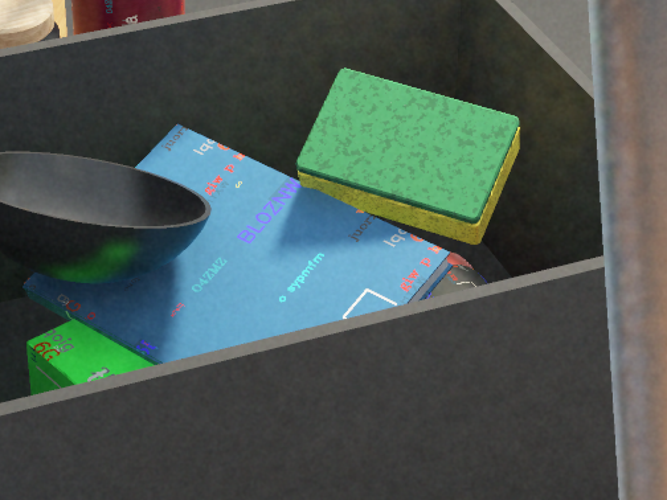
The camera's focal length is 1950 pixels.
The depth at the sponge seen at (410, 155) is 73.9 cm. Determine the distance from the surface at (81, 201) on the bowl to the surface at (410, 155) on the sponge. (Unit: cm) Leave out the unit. 13.1
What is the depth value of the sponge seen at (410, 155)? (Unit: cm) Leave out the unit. 73.9
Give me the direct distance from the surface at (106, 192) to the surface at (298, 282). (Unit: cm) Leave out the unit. 9.3
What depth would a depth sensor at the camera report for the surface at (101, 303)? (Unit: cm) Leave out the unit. 73.7
